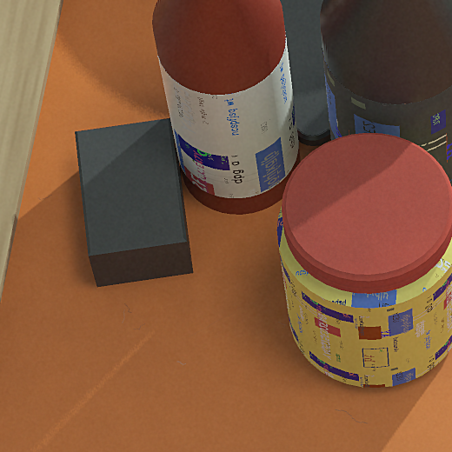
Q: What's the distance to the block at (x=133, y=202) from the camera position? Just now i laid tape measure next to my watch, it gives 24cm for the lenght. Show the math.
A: Actual span ≈ 7.5 cm
Opposite edges: (122, 125), (143, 280)
Span in the image = √((143 − 122)² + (280 − 125)²) = 156 px
Focal length ≈ 2470 px
Distance from the camera = focal length × actual span ÷ span in the image = 2470 × 7.5 ÷ 156 = 118.8 cm
